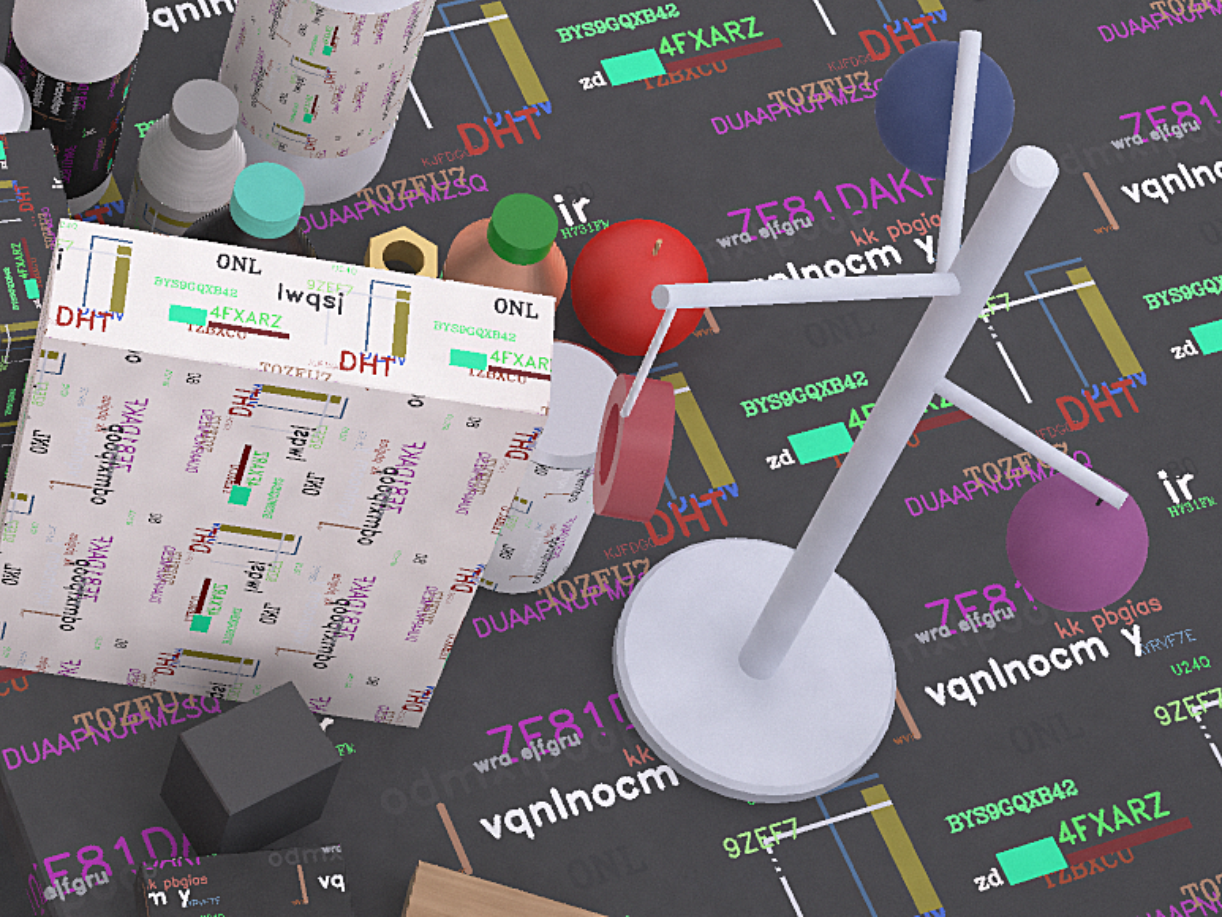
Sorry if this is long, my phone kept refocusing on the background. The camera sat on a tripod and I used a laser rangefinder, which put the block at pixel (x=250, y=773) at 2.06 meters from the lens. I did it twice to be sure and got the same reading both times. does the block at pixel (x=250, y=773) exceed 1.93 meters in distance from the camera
yes
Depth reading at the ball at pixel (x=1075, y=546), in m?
1.95 meters from the camera.
